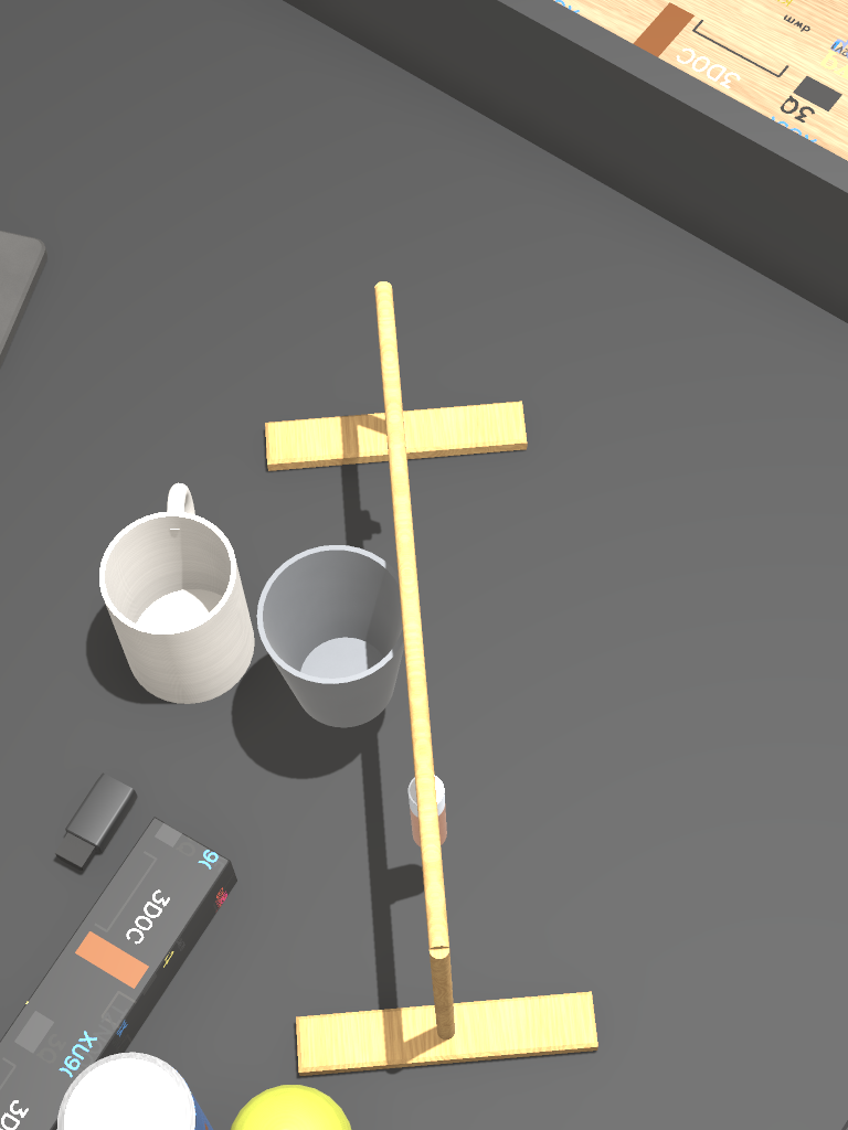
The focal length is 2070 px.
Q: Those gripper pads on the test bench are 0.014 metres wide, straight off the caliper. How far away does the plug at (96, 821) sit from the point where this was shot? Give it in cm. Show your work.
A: True span ≈ 2.5 cm
Endpoints: (76, 811), (113, 835)
Apparent span = √((113 - 76)² + (835 - 811)²) = 44 px
Distance from the camera = focal length · true span / apparent span = 2070 · 2.5 / 44 = 117.6 cm
